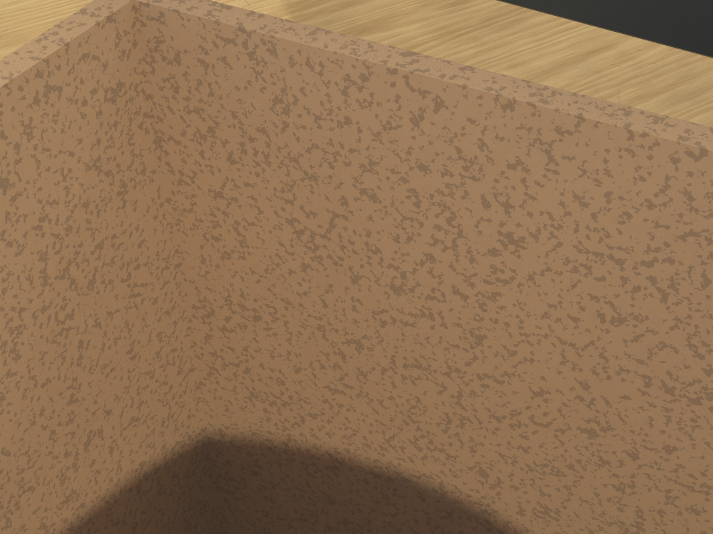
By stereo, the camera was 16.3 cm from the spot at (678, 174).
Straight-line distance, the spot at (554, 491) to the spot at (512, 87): 9.4 cm.
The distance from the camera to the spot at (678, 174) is 16.3 cm.
